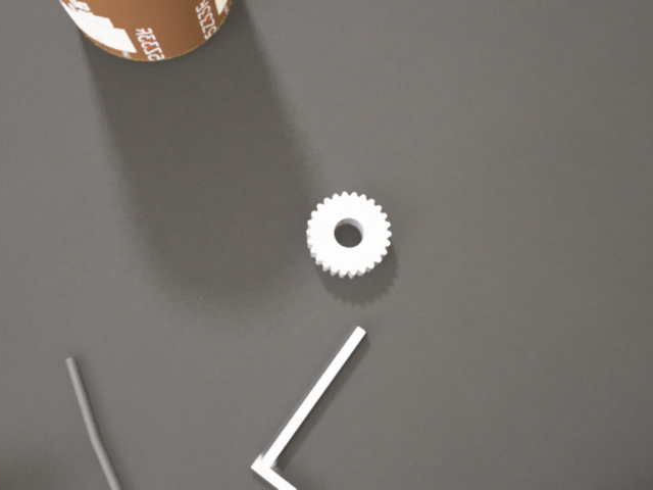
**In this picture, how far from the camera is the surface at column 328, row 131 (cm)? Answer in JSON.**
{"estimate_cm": 25}

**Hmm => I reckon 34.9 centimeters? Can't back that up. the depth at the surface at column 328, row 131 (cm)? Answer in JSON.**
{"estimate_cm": 25}

